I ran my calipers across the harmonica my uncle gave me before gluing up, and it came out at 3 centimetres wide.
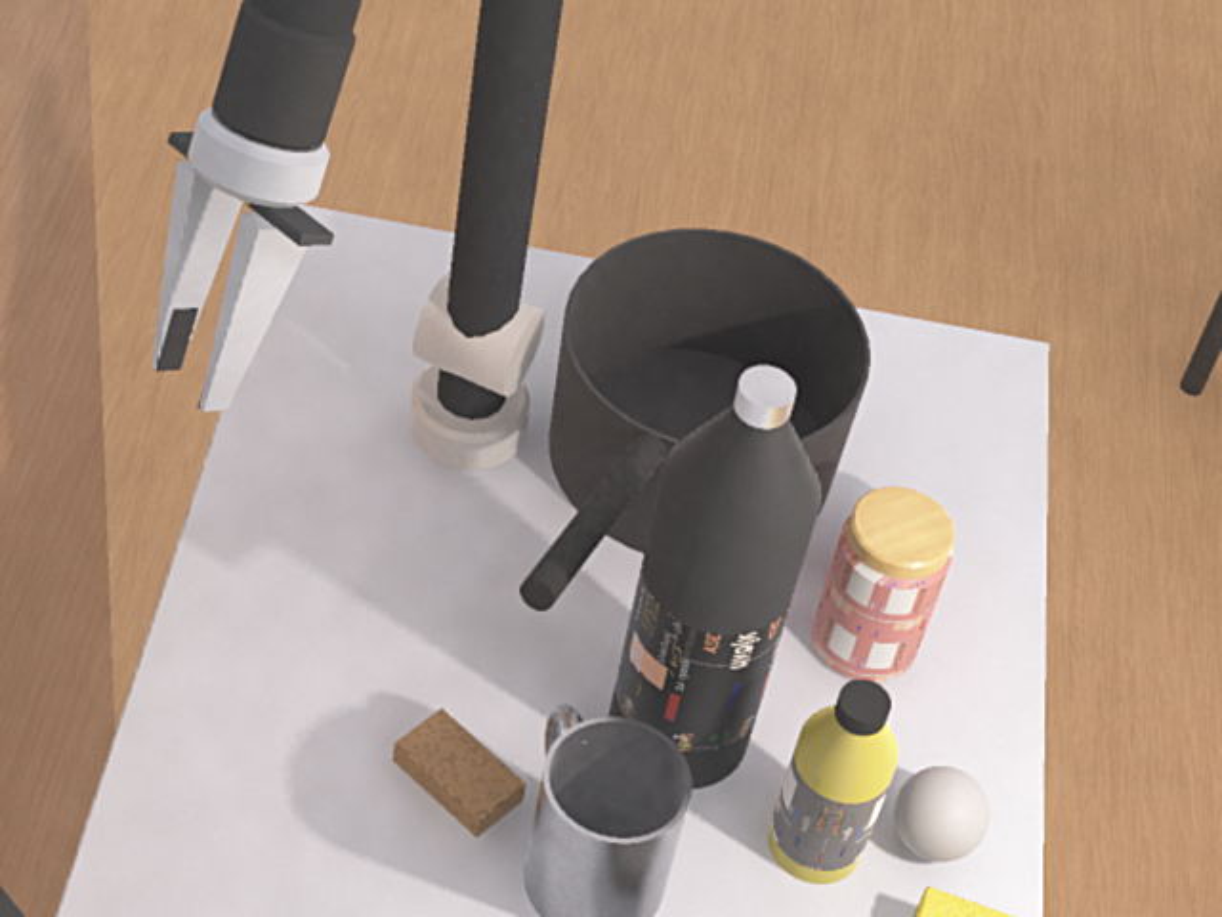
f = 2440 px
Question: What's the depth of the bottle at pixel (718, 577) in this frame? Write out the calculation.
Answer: Actual span ≈ 8.5 cm
Endpoints: (646, 551), (792, 595)
Span in the image = √((792 - 646)² + (595 - 551)²) = 152 px
Distance from the camera = focal length · actual span / span in the image = 2440 · 8.5 / 152 = 136.4 cm
